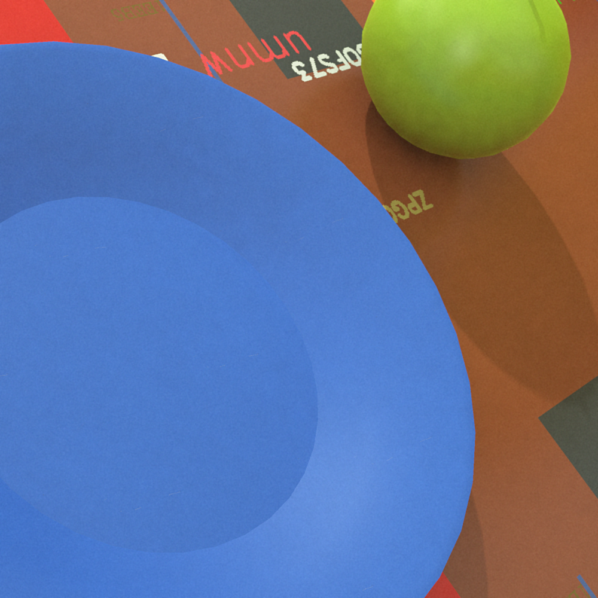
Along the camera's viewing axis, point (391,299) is 366 mm out.
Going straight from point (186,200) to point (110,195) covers 24 mm.
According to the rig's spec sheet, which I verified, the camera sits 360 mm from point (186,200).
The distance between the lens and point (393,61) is 398 mm.
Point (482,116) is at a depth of 396 mm.
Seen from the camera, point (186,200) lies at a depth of 360 mm.
